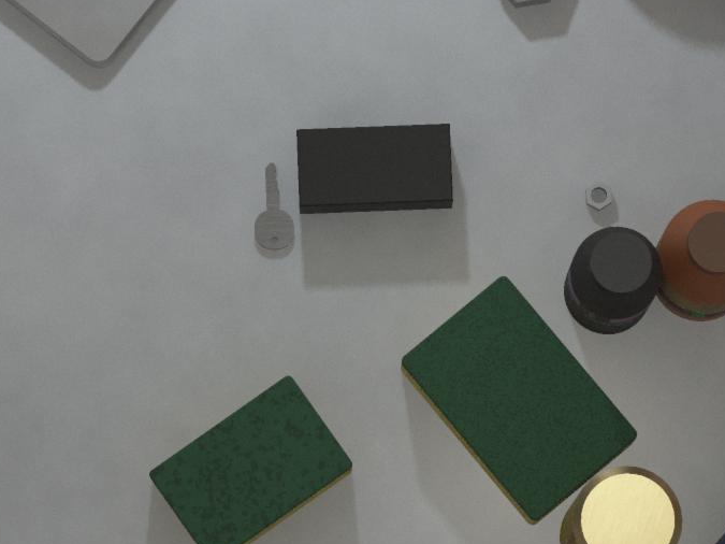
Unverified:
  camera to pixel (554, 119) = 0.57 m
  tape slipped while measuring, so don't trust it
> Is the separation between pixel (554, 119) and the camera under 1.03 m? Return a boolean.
False
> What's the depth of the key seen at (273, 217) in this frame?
2.16 m
